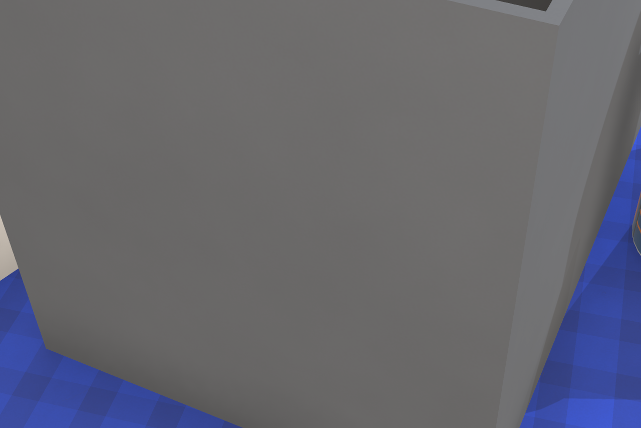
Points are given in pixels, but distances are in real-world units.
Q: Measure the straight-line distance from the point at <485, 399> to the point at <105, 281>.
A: about 15.1 centimetres
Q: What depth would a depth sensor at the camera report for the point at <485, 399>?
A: about 33.2 centimetres
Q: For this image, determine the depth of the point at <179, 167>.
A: about 32.4 centimetres
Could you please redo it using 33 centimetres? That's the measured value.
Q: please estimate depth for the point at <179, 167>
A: 33 centimetres
